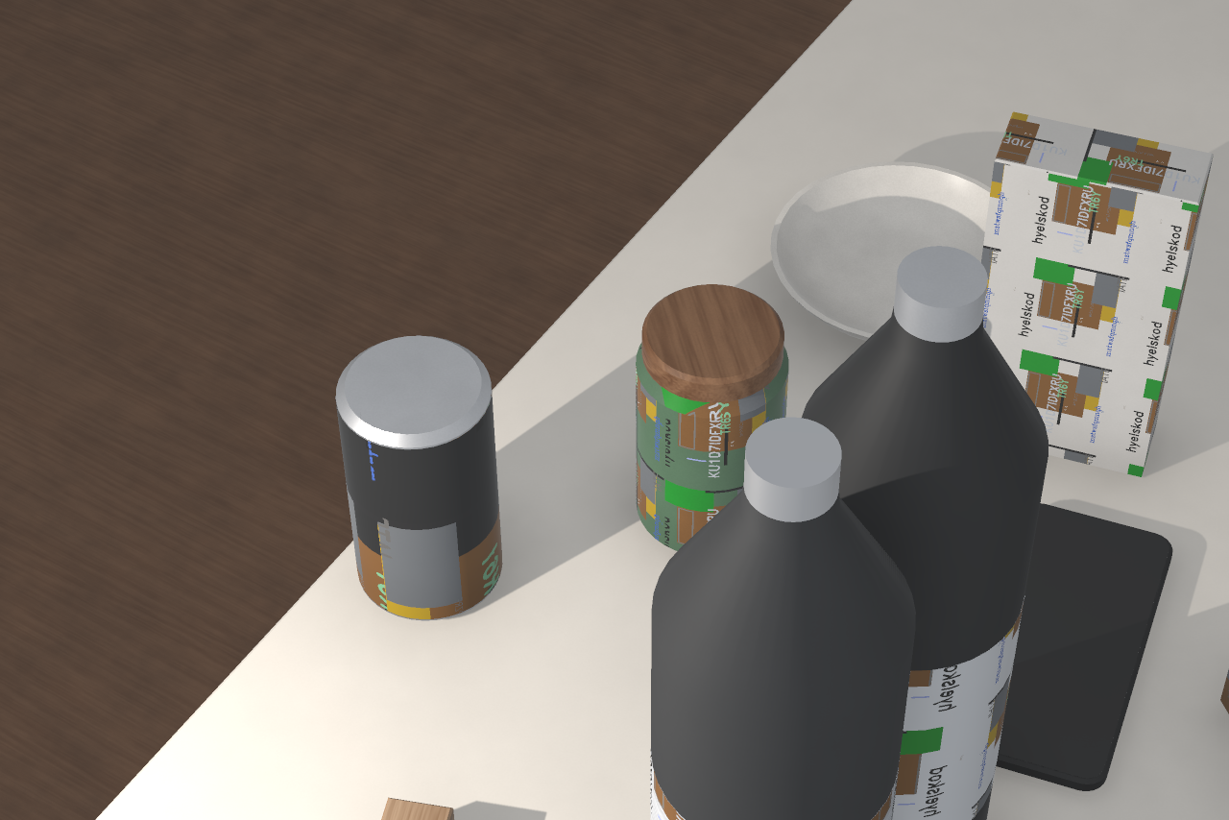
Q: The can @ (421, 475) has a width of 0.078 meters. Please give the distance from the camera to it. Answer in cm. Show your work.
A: Real size = 7.8 cm (as stated)
Endpoints: (346, 482), (496, 473)
Size in the image = √((496 - 346)² + (482 - 473)²) = 150 px
Focal length ≈ 2560 px
Depth = focal length · real size / size in the image = 2560 · 7.8 / 150 = 133.1 cm
